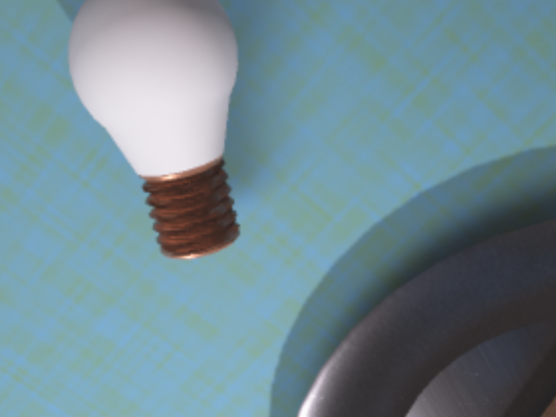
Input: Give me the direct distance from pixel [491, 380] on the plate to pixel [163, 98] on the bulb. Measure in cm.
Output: 16 cm
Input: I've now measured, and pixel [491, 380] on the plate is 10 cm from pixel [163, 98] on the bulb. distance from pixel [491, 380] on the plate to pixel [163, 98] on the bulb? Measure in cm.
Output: 10 cm
